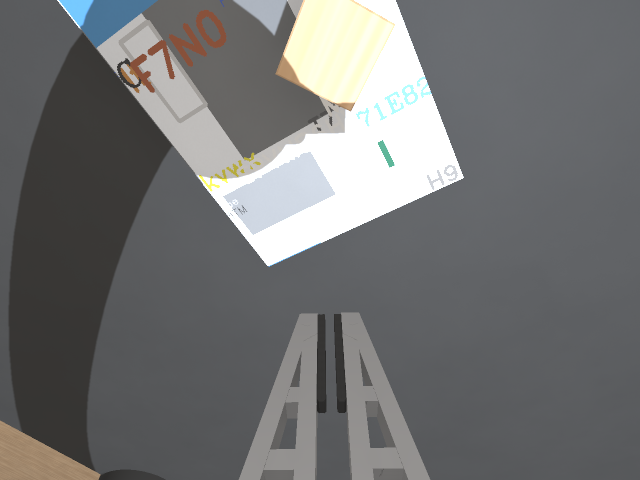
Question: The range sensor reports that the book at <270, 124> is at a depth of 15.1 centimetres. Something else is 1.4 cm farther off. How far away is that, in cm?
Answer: 16.5 cm

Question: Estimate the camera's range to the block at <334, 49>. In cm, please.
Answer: 11 cm

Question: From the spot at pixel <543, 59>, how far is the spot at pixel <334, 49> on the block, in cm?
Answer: 10 cm

